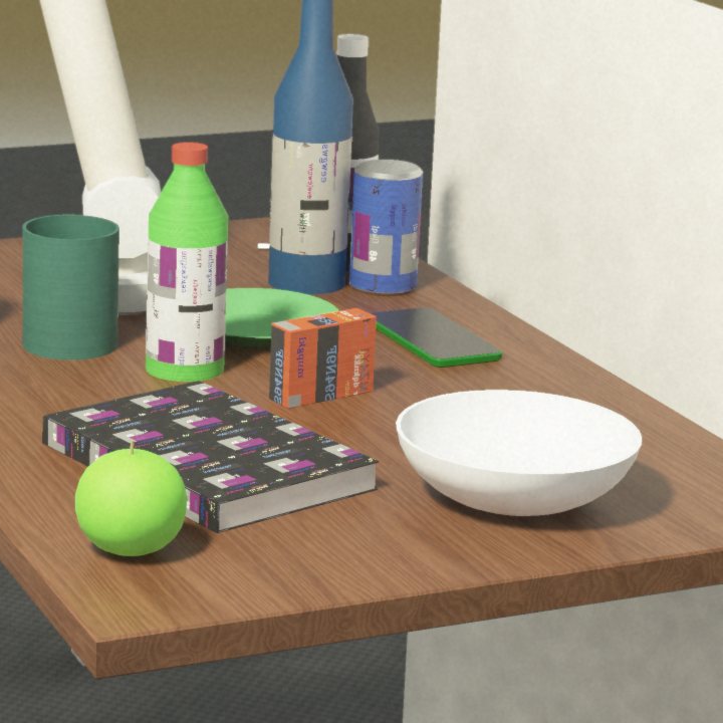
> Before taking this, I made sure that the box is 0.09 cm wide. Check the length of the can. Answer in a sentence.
It comes to about 0.13 metres.
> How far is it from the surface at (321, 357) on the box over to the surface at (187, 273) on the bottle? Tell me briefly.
Straight line: 0.14 metres.
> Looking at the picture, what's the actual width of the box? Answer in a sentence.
That 0.09 cm doesn't fit this picture. I'd estimate 0.09 metres.
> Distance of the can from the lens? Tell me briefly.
Roughly 2.41 metres from the viewpoint.
